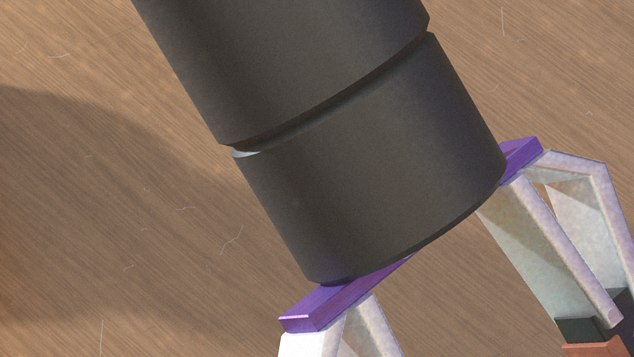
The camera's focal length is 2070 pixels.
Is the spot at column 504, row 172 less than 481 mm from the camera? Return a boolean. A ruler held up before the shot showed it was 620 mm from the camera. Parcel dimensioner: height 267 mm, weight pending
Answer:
False.
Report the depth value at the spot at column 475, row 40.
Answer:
1122 mm.
